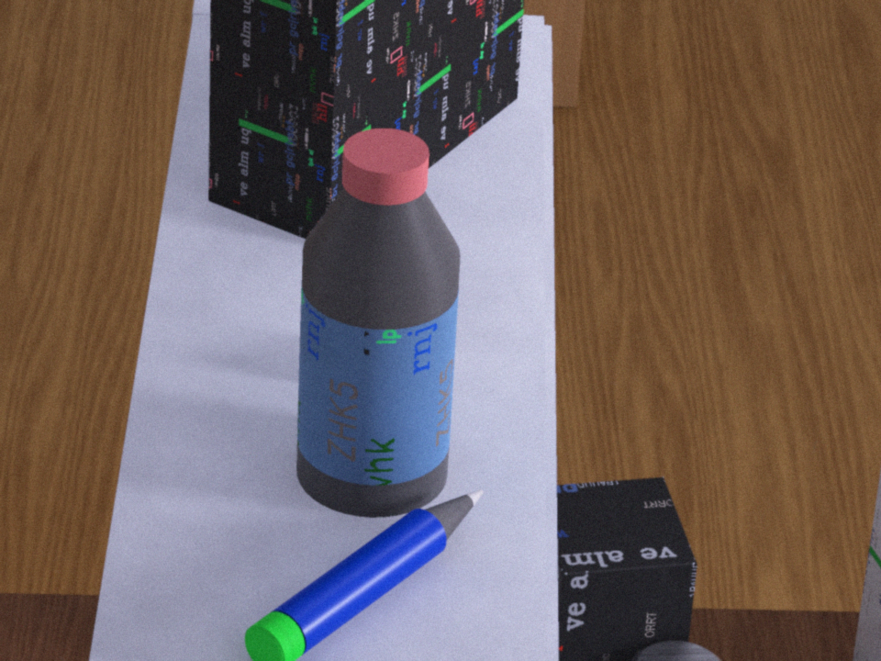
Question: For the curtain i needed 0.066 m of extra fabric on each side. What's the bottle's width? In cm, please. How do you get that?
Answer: Depth ≈ 124.1 cm
Edges: (300, 319), (456, 327)
Size in the image = √((456 − 300)² + (327 − 319)²) = 156 px
Focal length ≈ 3470 px
True size = depth × size in the image ÷ focal length = 124.1 × 156 ÷ 3470 = 5.6 cm
